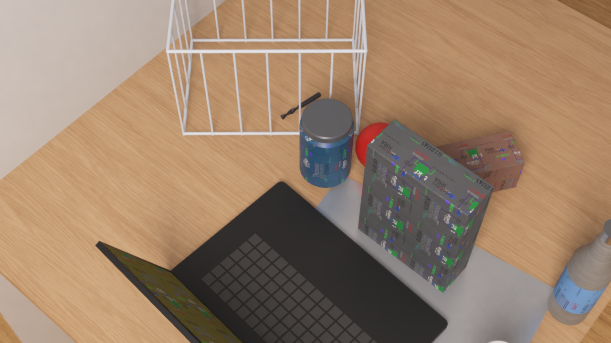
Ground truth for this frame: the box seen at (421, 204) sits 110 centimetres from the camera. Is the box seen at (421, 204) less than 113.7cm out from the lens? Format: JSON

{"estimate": true}

